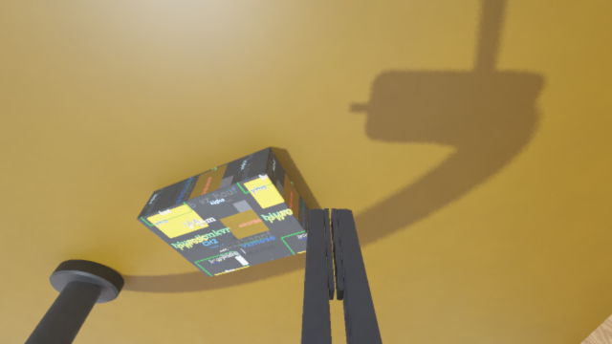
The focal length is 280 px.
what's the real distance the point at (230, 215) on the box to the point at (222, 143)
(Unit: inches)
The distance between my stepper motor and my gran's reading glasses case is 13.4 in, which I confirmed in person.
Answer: 2.7 in
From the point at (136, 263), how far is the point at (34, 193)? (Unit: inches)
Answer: 5.8 in
